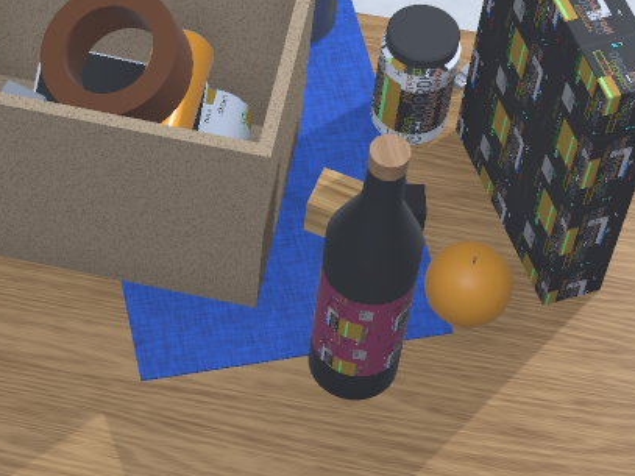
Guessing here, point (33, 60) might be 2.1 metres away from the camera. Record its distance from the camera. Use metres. 1.83 meters
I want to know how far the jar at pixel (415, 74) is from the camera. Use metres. 1.77 meters
